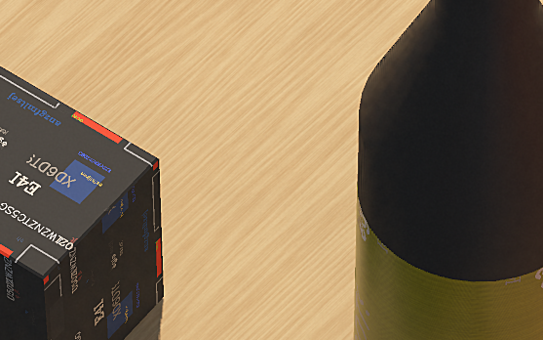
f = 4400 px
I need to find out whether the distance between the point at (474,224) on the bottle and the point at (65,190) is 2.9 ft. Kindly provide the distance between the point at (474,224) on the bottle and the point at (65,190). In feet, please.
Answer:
Around 0.6 ft, point to point.
